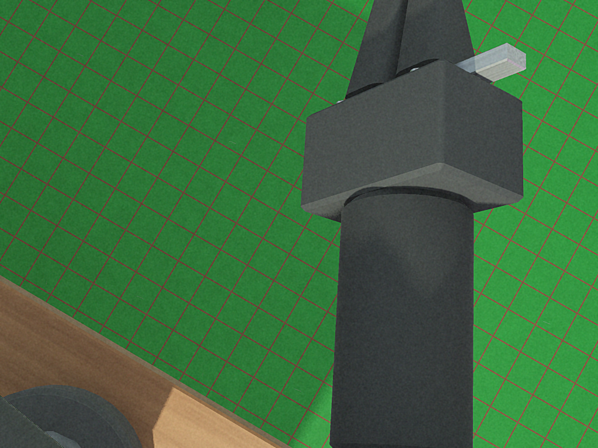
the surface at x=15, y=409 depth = 51 cm.
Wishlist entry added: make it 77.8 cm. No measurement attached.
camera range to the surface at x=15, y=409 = 51 cm.
